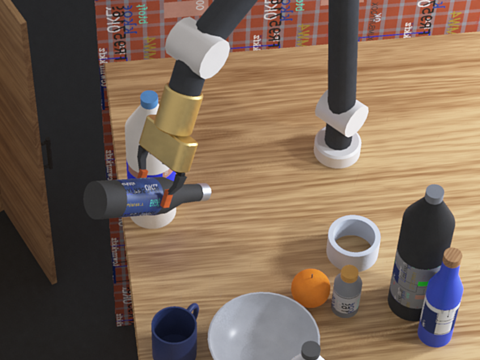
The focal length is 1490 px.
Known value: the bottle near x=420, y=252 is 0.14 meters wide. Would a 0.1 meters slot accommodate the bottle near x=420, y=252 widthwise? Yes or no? No.
